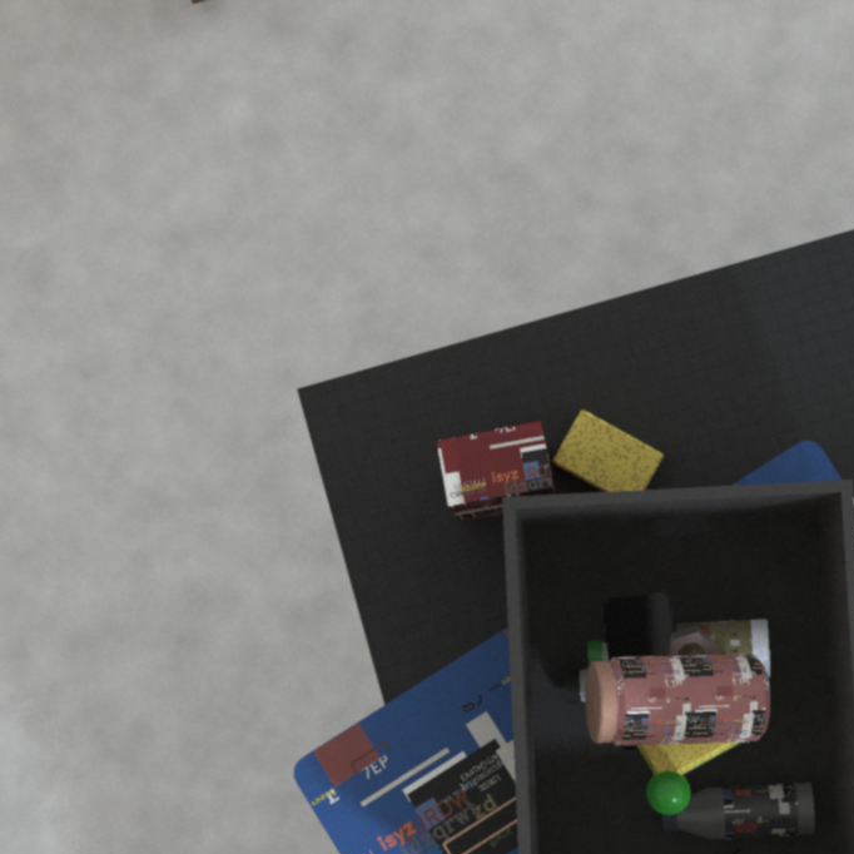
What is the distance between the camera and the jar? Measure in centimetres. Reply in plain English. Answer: Close to 180 centimeters.
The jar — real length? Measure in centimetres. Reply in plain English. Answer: 16 centimeters.
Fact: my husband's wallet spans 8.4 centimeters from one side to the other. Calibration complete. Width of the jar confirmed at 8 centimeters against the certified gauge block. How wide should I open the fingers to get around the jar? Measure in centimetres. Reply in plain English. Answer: 8 centimeters wide.
